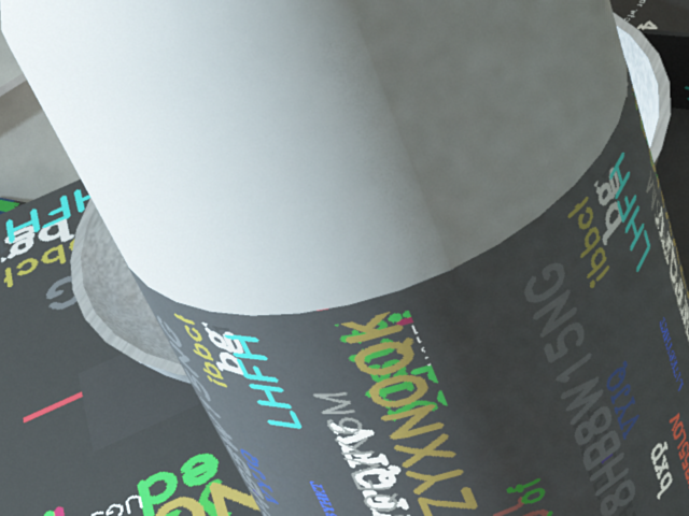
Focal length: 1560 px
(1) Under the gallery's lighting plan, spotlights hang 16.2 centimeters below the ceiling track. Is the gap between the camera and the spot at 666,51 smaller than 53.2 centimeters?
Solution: yes
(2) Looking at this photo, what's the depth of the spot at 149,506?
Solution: around 40.5 centimeters
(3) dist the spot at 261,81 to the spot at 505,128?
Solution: around 3.1 centimeters
